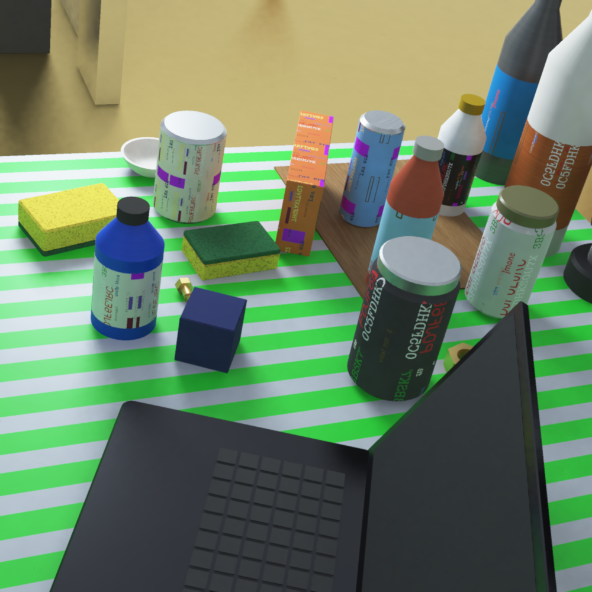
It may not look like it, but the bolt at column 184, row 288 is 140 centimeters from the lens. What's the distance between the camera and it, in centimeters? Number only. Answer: 140
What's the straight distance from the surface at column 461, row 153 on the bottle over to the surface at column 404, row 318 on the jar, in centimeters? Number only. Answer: 48.7
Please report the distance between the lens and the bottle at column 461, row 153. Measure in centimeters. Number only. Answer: 162.3
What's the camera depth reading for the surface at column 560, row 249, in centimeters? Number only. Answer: 167.4
